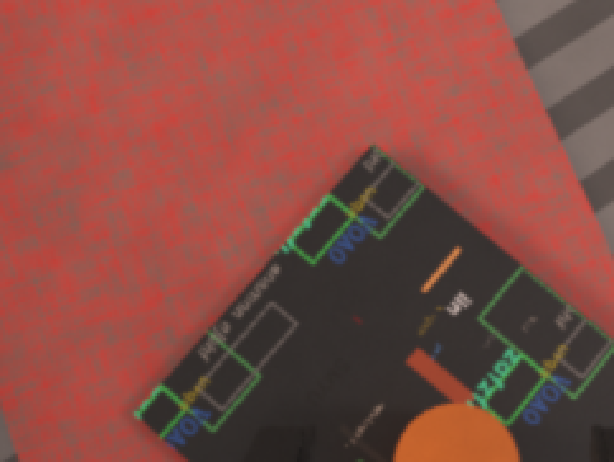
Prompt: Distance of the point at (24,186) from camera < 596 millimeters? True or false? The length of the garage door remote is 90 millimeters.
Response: True

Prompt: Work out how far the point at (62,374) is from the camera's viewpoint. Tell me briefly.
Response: Around 458 millimeters.

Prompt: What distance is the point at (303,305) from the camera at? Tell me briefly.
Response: 442 millimeters from the camera.

